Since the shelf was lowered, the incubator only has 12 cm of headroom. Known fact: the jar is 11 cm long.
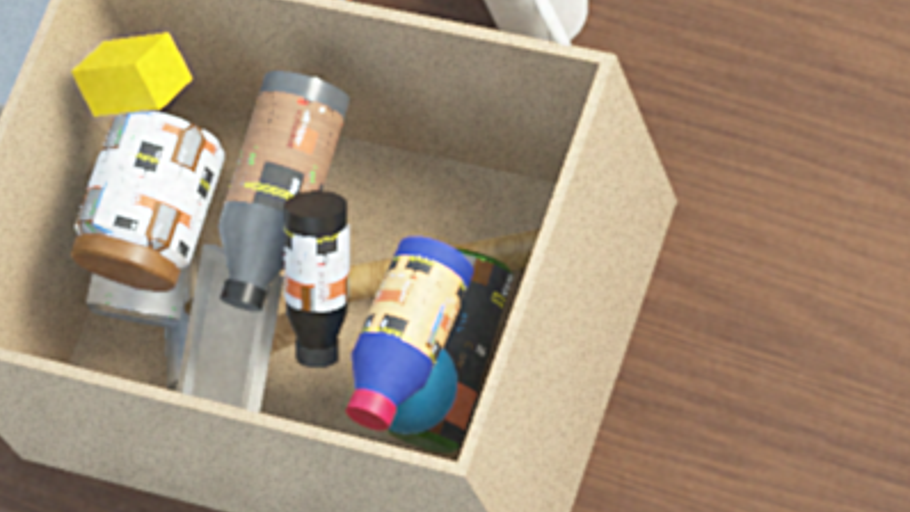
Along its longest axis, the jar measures 11 cm.
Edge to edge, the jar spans 7 cm.
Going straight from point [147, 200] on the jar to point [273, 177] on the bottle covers 8 cm.
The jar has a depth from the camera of 217 cm.
